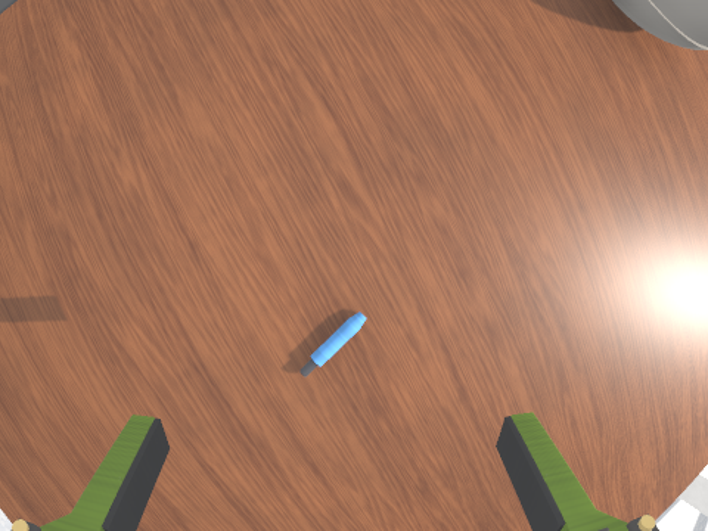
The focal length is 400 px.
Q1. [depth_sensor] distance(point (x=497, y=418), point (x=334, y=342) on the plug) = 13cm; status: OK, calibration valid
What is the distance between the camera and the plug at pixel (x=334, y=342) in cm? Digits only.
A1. 22.3

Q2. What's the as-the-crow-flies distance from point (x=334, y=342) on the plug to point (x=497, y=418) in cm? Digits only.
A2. 13

